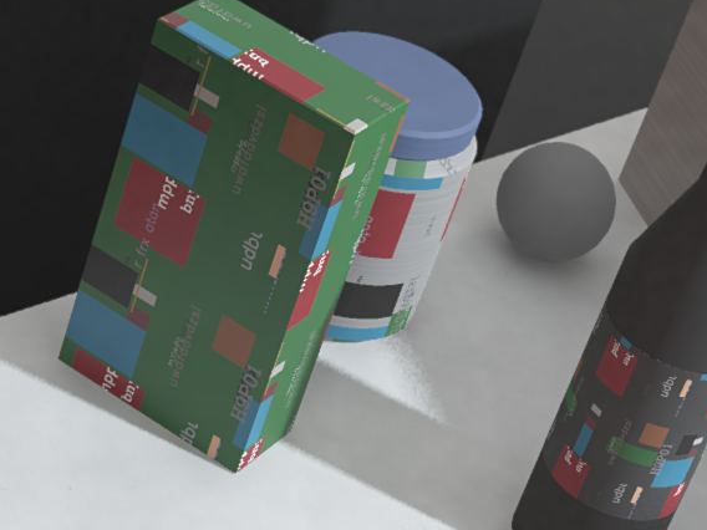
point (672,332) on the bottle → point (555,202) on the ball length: 23.9cm
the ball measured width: 5.7cm
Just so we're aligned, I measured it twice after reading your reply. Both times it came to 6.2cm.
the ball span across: 6.2cm
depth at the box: 107.4cm
